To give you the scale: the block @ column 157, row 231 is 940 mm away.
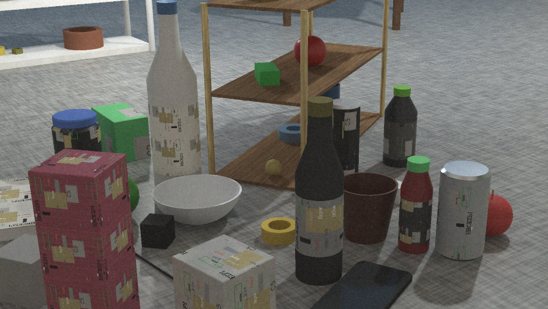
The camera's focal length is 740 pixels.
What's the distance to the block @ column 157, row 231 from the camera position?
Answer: 940 mm from the camera.
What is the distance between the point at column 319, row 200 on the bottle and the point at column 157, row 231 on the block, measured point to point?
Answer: I get 237 mm.
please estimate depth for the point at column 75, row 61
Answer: That's 1941 mm.
